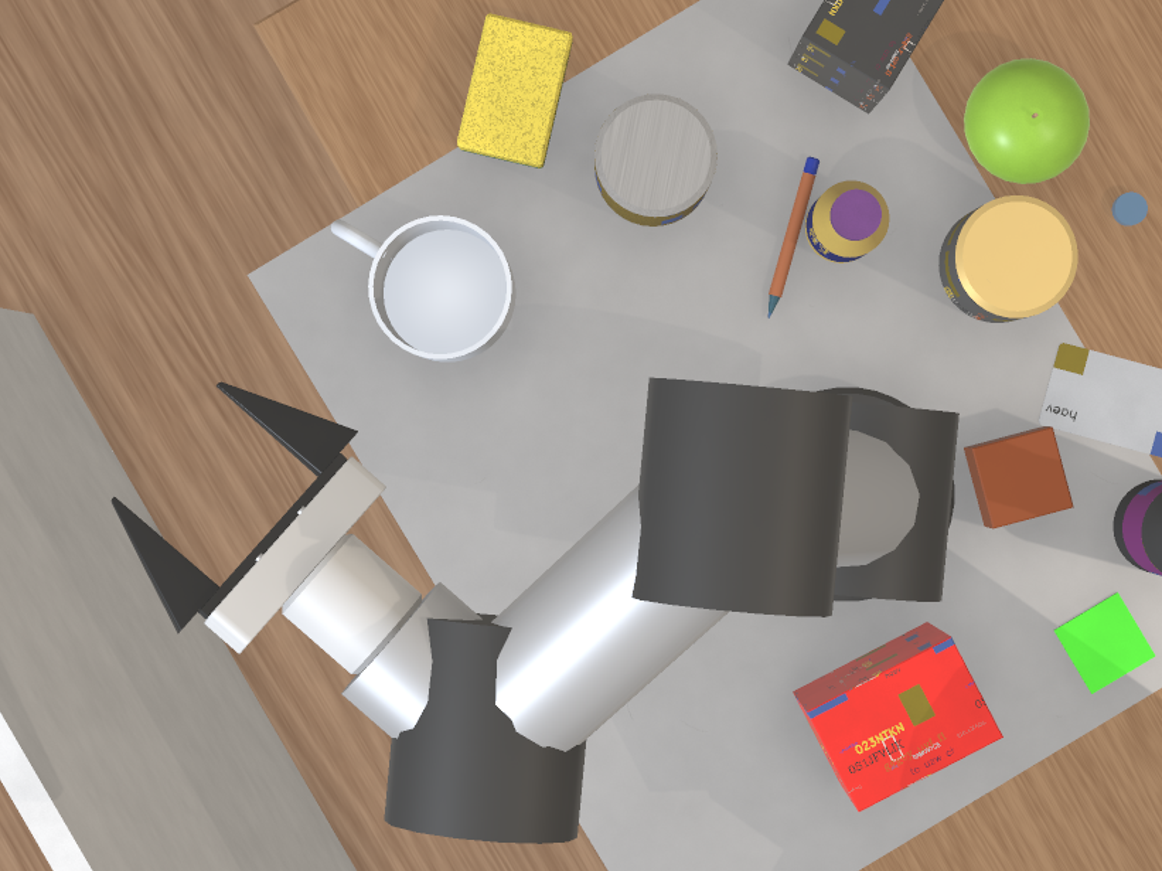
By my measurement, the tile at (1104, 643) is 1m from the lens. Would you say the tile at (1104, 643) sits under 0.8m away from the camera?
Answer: No.
